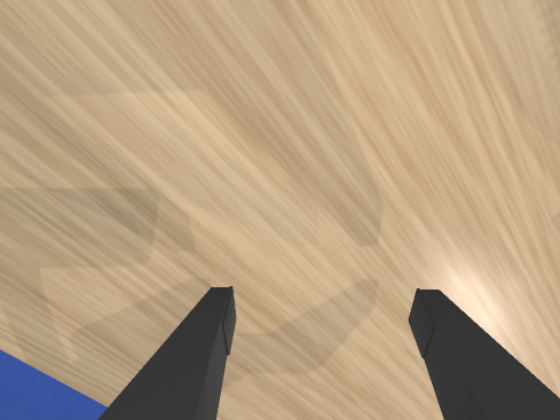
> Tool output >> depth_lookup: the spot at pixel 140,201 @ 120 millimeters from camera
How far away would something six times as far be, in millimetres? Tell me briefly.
That would be 720 millimeters.
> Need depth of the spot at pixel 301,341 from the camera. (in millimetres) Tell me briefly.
The range from the camera to the spot at pixel 301,341 is 158 millimeters.
